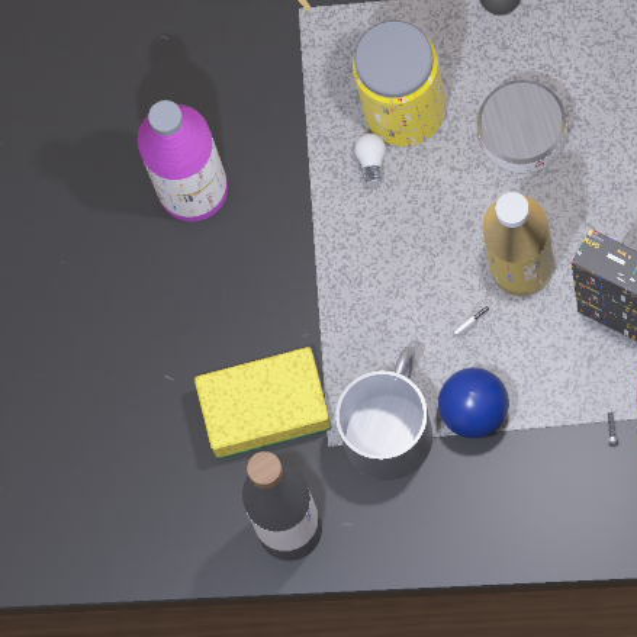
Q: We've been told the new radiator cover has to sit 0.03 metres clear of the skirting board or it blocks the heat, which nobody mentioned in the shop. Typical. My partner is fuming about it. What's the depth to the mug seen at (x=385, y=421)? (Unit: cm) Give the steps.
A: Physical span ≈ 8.4 cm
Opposite edges: (339, 426), (425, 407)
Span in the image = √((425 − 339)² + (426 − 407)²) = 88 px
Focal length ≈ 4510 px
Depth = focal length × physical span / span in the image = 4510 × 8.4 / 88 = 430.5 cm
